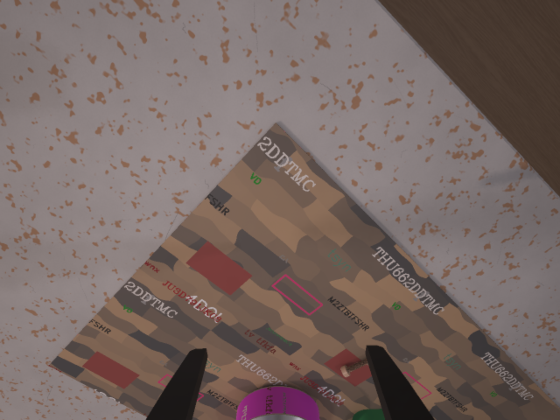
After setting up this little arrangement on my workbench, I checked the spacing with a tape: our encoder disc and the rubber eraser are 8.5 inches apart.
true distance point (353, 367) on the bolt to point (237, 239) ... 6.6 inches
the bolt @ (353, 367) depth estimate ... 10.8 inches
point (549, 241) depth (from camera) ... 9.1 inches
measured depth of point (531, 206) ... 8.6 inches
